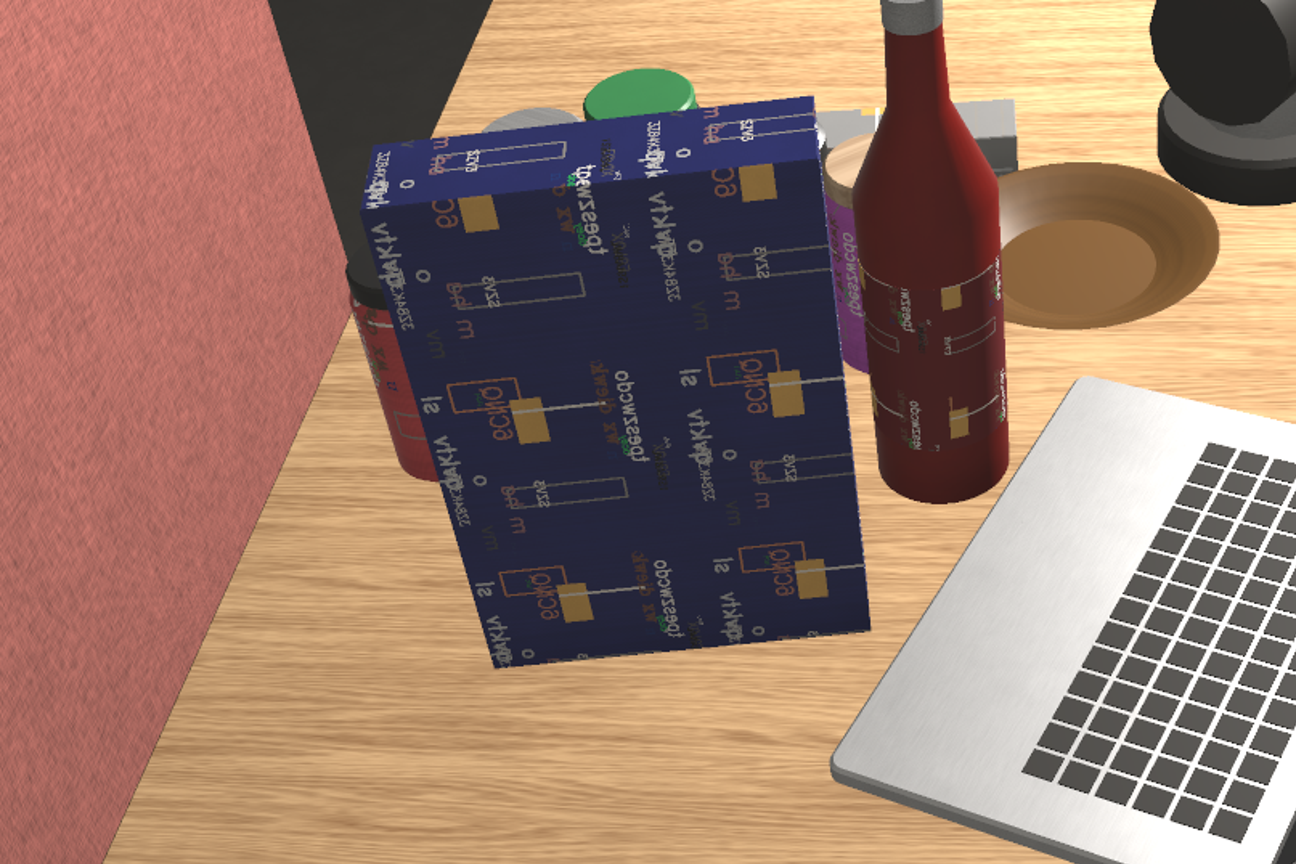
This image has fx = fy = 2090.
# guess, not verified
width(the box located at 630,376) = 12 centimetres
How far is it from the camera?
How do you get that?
Actual size ~ 20.4 cm
Edges: (418, 409), (842, 363)
Size in the image = sqrt((842 - 418)**2 + (409 - 363)**2) = 426 px
Distance from the camera = focal length * actual size / size in the image = 2090 * 20.4 / 426 = 100.1 cm
